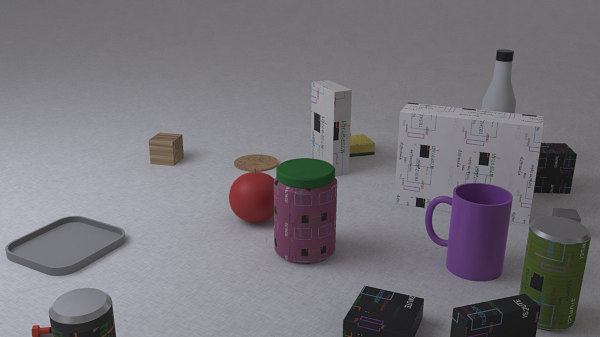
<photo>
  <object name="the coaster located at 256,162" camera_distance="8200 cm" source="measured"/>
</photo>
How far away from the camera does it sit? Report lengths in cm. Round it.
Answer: That 8200 cm doesn't fit this picture. I'd estimate 125 cm.
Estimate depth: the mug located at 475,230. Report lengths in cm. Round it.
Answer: 82 cm.
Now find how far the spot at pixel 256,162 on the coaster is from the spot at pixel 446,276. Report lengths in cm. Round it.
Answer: 51 cm.
